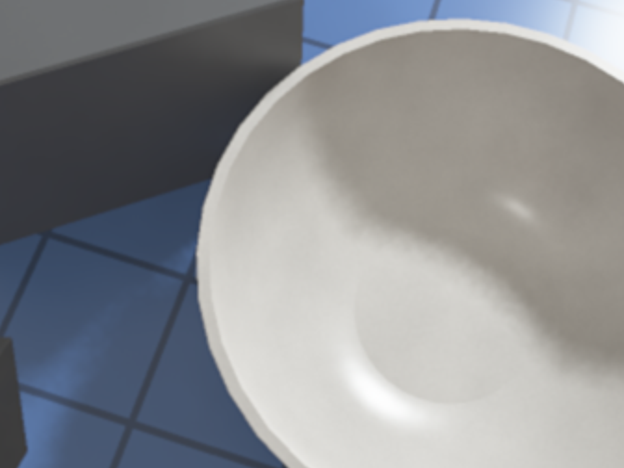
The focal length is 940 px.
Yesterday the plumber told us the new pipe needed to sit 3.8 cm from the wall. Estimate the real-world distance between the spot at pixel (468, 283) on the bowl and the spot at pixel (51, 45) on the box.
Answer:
13.7 cm
